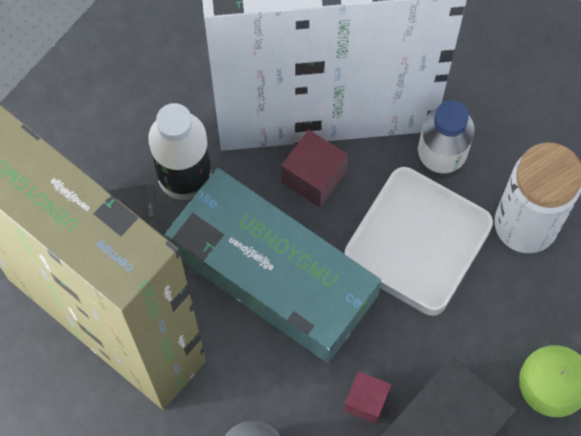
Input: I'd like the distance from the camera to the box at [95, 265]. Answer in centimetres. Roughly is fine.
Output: 95 cm
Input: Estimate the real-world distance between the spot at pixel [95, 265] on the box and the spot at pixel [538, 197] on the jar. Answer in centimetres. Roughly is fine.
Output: 41 cm
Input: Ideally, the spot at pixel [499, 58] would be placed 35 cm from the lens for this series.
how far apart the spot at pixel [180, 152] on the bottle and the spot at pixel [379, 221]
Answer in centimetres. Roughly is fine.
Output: 21 cm
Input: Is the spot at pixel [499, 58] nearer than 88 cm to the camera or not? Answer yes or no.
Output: no
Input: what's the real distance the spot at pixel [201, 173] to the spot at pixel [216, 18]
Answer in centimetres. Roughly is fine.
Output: 22 cm
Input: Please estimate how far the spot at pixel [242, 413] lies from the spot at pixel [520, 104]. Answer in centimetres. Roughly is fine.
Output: 40 cm
